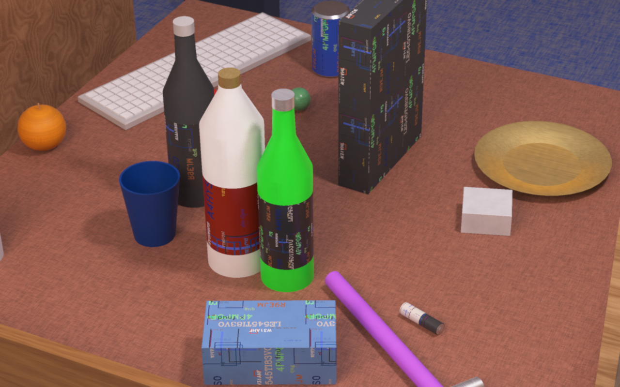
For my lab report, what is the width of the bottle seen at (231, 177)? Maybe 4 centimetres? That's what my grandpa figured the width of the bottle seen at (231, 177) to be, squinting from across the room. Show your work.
Depth ~ 188.4 cm
Endpoints: (202, 174), (256, 171)
Size in pixels = sqrt((256 - 202)**2 + (174 - 171)**2) = 54 px
Focal length ~ 1380 px
True size = depth * size in pixels / focal length = 188.4 * 54 / 1380 = 7.4 cm
